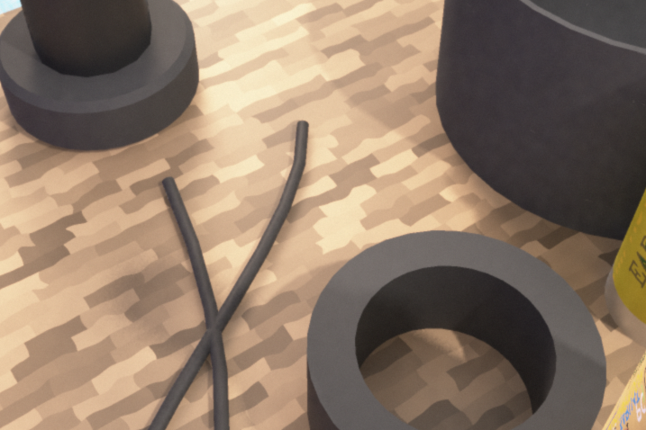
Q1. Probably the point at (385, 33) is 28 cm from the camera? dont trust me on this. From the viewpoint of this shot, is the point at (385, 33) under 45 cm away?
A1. No.

